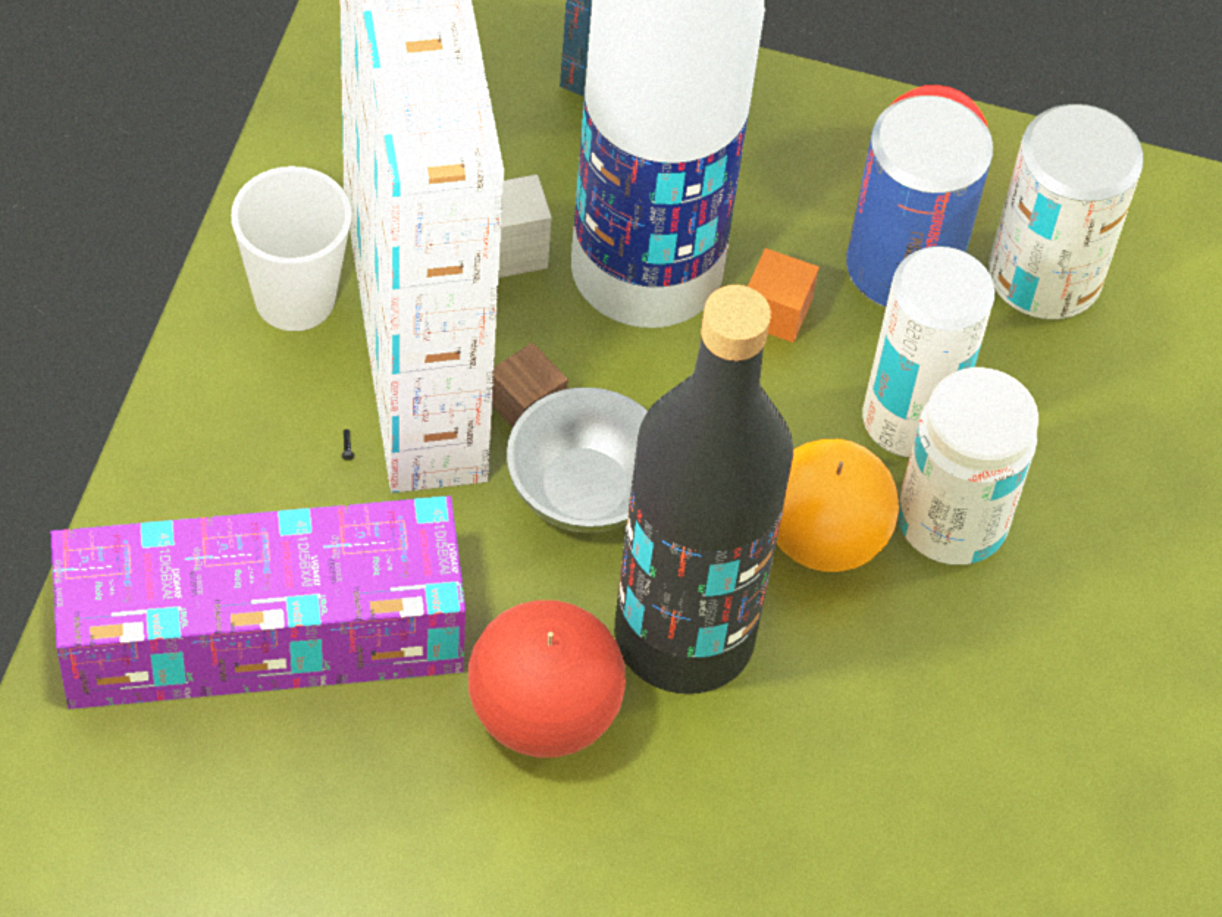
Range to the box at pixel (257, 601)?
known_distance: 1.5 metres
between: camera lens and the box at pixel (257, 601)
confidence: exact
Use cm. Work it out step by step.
Depth = 150.0 cm (as stated)
Answer: 150.0 cm
